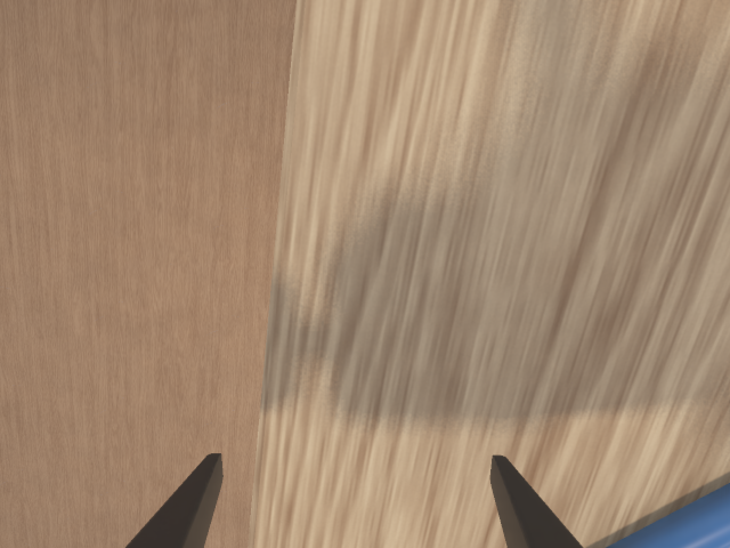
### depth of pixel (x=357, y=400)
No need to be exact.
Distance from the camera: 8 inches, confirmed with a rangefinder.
8 inches.

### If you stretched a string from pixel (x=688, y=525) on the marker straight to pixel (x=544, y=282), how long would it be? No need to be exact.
Approx. 4 inches.

